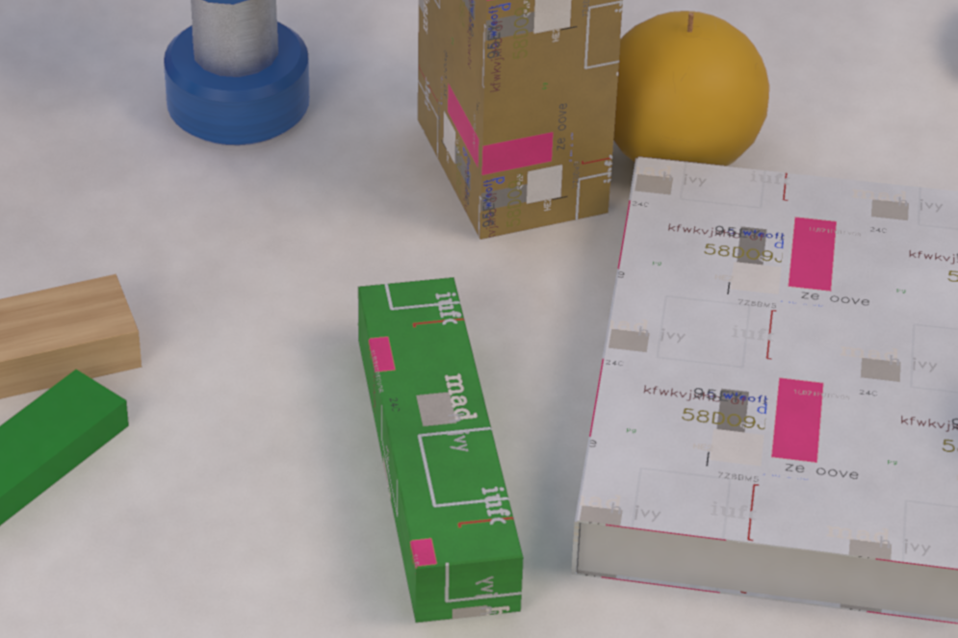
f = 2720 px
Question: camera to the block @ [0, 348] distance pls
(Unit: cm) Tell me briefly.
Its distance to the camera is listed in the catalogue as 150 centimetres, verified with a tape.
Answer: No need to estimate: it's 150 centimetres.

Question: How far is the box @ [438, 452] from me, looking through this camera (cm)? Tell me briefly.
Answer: 141.6 centimetres.

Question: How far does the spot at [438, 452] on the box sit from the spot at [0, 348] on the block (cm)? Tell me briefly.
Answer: I get 25.8 centimetres.

